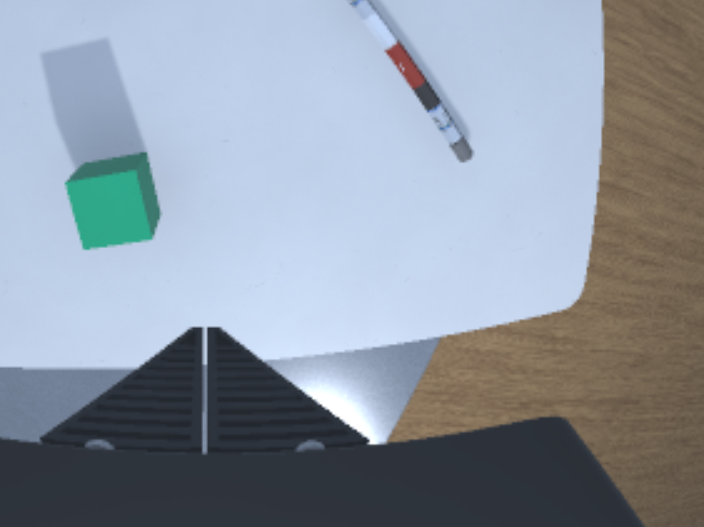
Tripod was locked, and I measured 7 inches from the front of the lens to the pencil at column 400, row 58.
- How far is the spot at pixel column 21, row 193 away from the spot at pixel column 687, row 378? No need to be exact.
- Approximately 58 inches
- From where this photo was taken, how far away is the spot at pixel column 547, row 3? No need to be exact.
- Approximately 7 inches
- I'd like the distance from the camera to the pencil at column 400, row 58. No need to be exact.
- 7 inches
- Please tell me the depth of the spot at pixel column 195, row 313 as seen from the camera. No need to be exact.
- Approximately 8 inches
